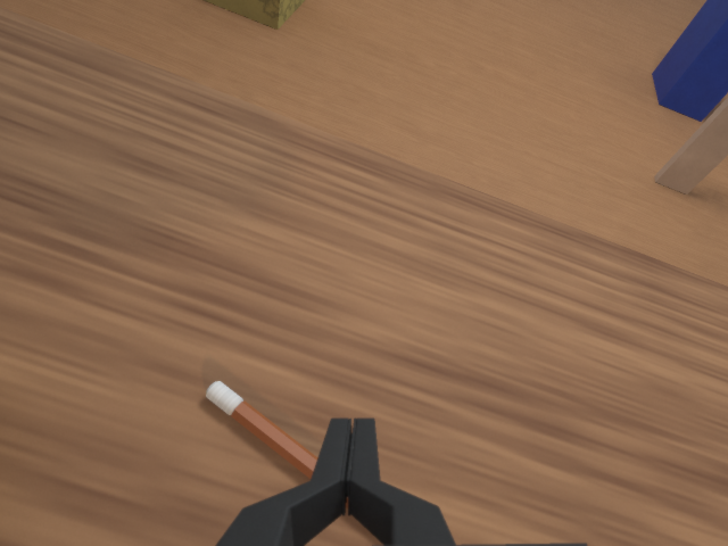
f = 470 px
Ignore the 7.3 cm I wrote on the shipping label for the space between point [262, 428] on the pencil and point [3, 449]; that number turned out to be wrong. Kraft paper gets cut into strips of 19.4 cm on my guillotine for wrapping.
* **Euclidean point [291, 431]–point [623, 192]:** 149 cm
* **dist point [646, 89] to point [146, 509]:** 225.4 cm
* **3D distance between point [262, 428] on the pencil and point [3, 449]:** 8.3 cm
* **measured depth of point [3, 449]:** 16.8 cm
